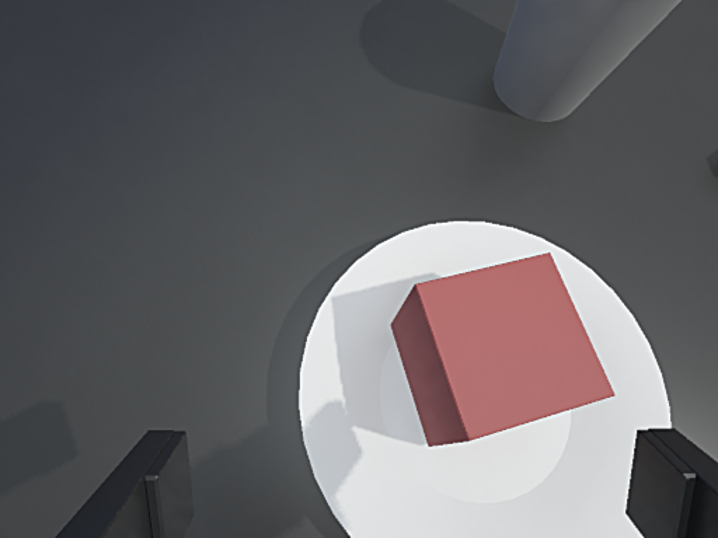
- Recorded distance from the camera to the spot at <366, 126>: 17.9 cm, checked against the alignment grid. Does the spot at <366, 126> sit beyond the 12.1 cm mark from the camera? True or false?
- True
